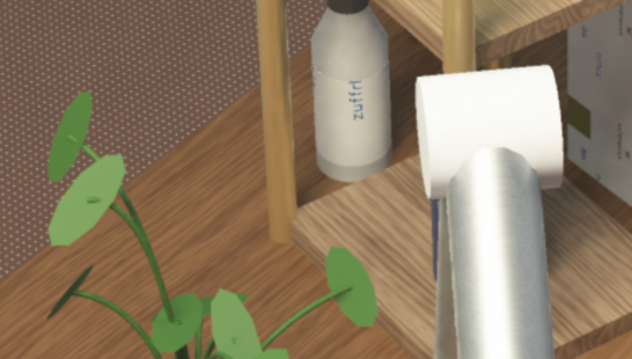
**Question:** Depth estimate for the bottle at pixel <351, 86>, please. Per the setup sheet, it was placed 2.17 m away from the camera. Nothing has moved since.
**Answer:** 2.17 m

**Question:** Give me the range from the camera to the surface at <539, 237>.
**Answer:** 1.63 m

